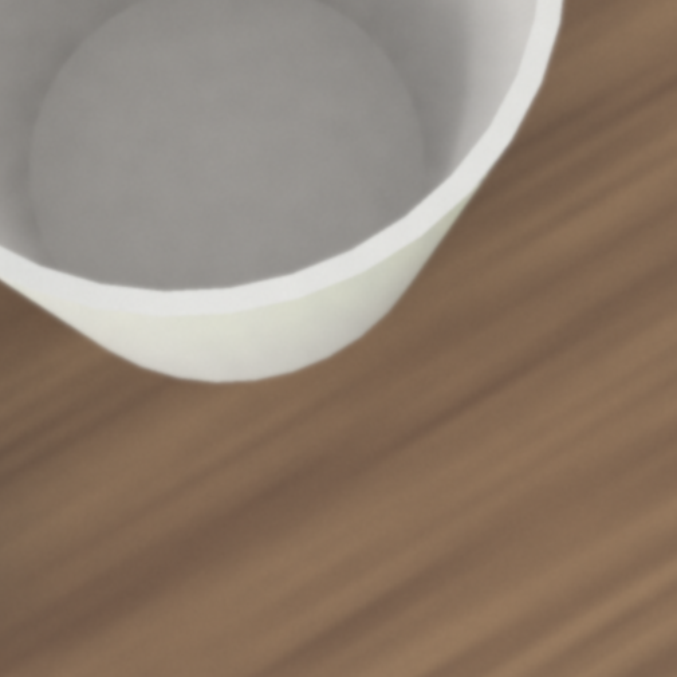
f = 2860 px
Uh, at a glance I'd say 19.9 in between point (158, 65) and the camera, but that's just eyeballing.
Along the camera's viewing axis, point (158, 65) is 16.8 in out.
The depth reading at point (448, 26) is 15.6 in.
